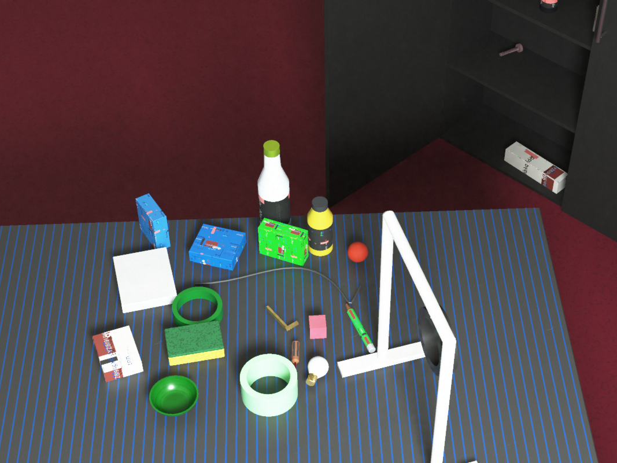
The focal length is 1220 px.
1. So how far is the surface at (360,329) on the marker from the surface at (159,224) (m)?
0.44
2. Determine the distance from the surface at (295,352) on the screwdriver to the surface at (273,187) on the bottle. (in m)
0.32
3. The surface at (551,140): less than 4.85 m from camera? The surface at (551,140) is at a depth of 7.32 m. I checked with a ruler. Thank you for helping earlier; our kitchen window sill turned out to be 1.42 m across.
nope
